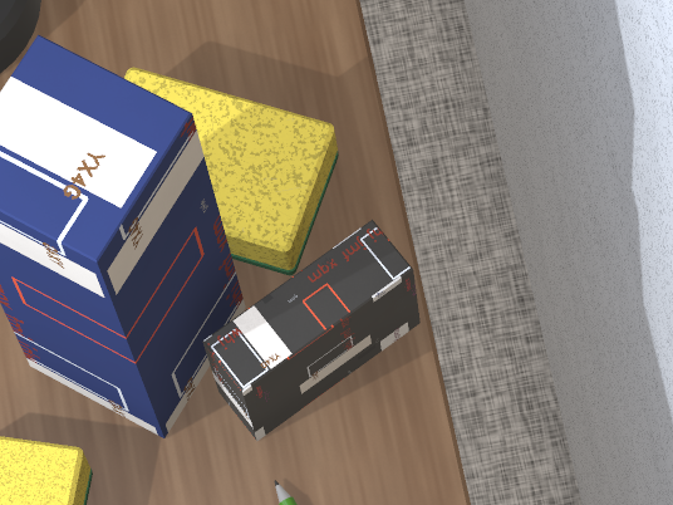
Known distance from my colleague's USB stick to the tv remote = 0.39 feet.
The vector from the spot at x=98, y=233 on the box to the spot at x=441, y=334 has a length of 3.6 feet.
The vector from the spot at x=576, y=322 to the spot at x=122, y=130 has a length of 2.5 feet.
